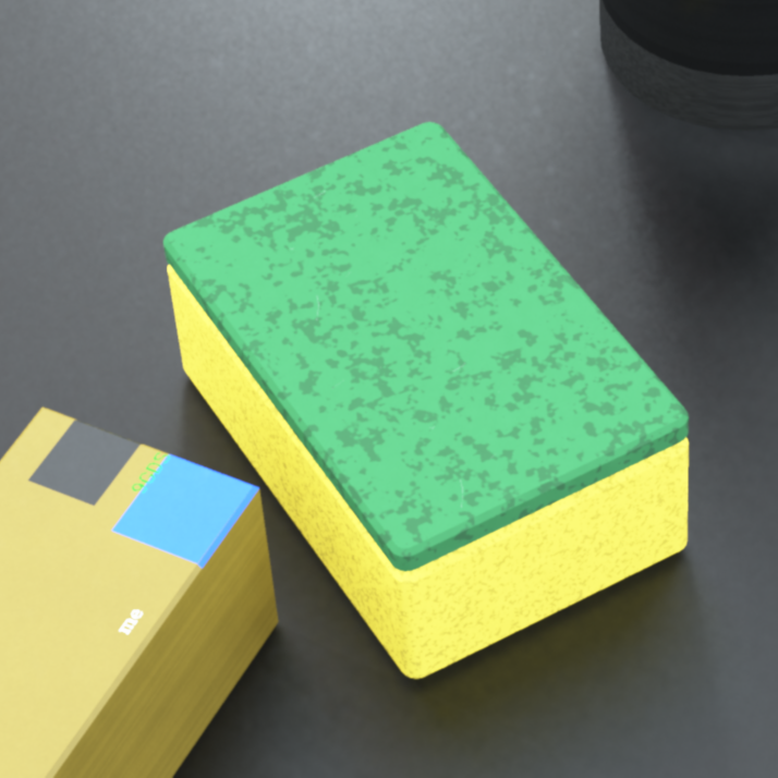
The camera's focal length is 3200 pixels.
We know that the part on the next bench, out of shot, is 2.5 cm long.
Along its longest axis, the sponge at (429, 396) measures 9.6 cm.
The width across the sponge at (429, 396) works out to 6.7 cm.
